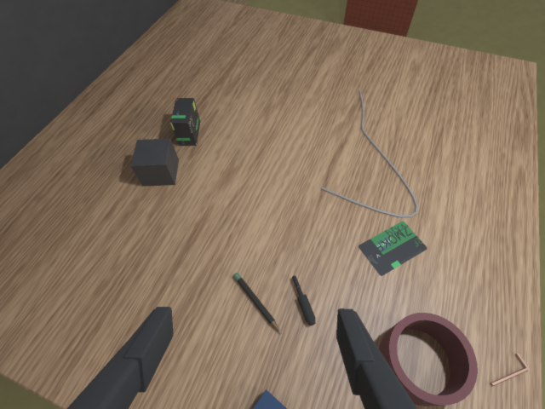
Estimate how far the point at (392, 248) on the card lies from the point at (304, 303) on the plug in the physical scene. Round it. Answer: 0.16 m
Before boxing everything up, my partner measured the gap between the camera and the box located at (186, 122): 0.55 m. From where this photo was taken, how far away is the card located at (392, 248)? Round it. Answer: 0.48 m
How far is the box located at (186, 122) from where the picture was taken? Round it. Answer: 0.55 m
